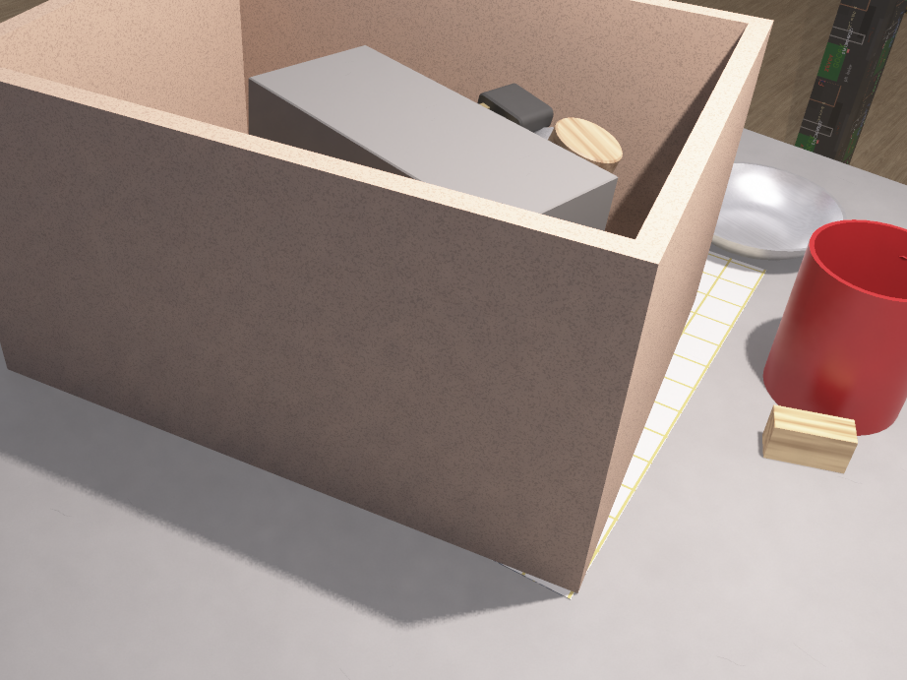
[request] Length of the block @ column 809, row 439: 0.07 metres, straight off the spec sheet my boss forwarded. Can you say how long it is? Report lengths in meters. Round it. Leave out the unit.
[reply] 0.07
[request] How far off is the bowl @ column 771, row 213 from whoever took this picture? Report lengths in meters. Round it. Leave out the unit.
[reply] 1.11
